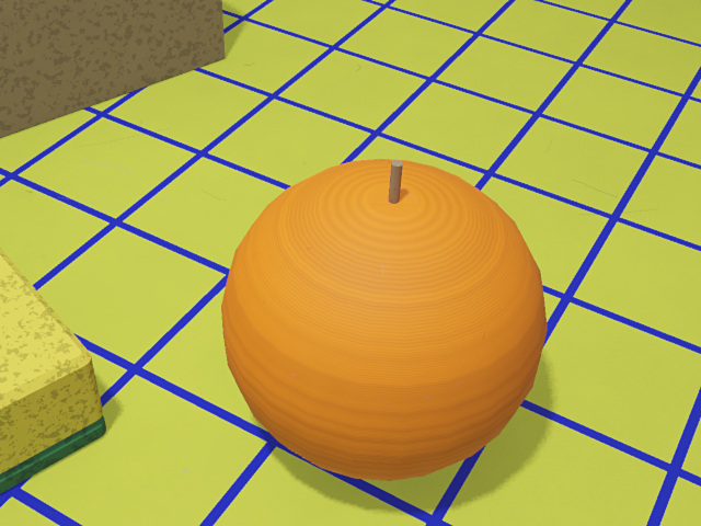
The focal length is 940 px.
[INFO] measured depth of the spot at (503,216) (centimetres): 22.1
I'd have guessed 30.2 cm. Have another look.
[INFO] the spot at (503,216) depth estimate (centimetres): 22.1
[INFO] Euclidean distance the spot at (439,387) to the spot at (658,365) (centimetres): 10.6
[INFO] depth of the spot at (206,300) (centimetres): 28.8
